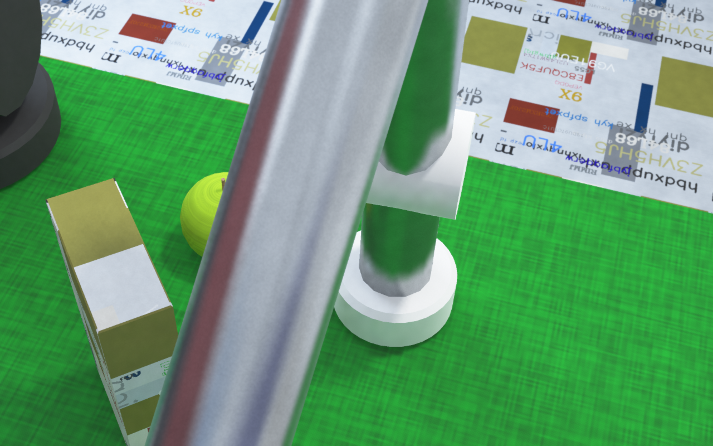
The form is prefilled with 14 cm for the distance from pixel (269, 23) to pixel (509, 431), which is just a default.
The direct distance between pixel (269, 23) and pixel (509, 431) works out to 133 cm.
